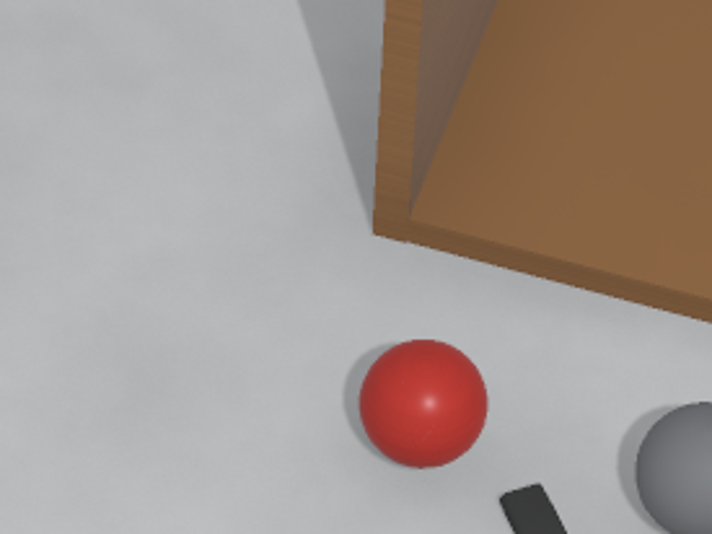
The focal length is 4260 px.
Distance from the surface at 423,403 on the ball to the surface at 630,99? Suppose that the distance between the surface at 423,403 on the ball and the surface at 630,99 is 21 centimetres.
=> The segment joining the surface at 423,403 on the ball and the surface at 630,99 has a length of 21 centimetres.
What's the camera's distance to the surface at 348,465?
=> The camera is separated from the surface at 348,465 by 169.2 centimetres.
